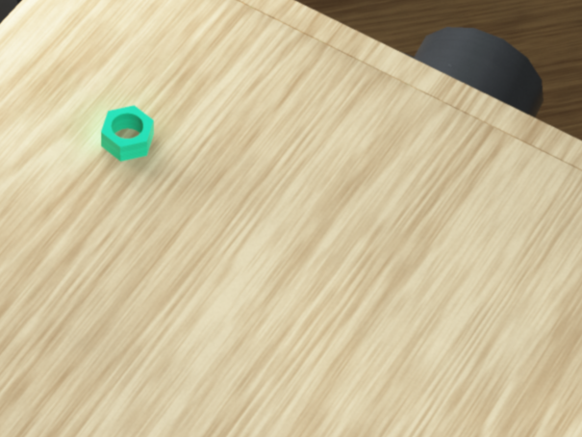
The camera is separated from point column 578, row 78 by 258.2 cm.
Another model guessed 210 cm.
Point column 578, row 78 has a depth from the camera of 258.2 cm.
